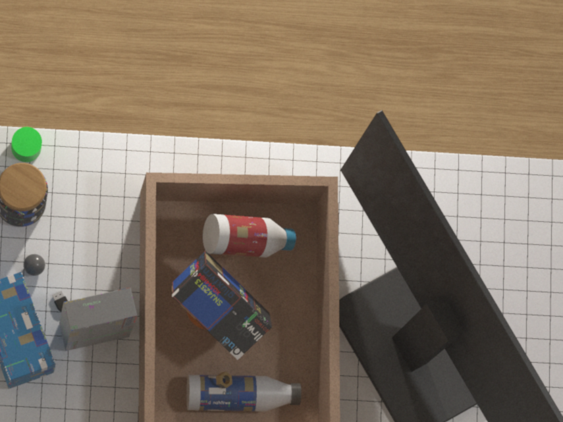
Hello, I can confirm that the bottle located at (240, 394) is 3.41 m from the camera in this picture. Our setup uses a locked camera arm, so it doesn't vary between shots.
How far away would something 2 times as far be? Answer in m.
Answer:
6.82
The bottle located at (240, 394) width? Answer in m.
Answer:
0.05
